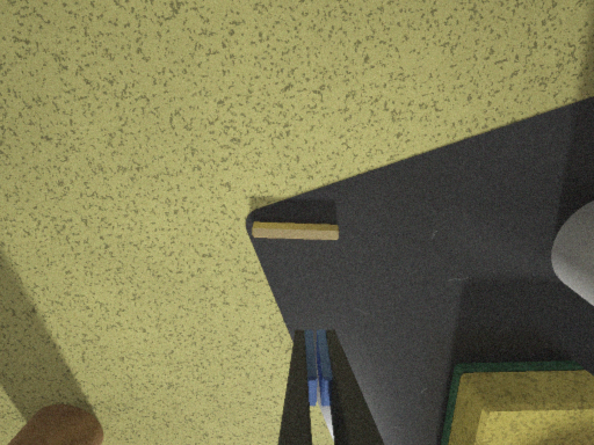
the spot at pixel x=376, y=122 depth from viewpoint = 13 centimetres
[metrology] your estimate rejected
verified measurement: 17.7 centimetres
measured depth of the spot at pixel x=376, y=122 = 17.7 centimetres
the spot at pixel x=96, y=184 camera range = 18.7 centimetres
